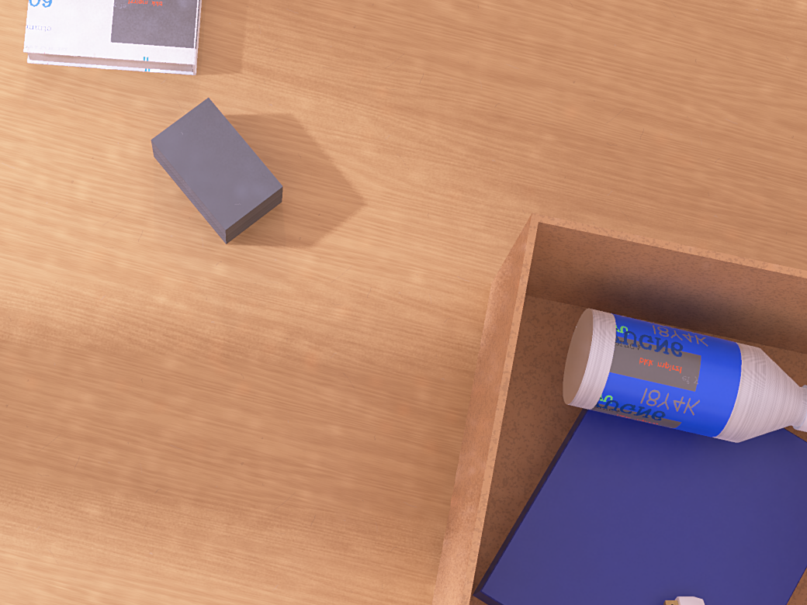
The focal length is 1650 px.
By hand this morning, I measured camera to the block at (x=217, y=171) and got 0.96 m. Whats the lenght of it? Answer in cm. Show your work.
Distance from the camera ≈ 96.0 cm (your figure)
Opposite edges: (176, 121), (257, 219)
Size in pixels = √((257 − 176)² + (219 − 121)²) = 127 px
Actual size = distance from the camera × size in pixels / focal length = 96.0 × 127 / 1650 = 7.4 cm
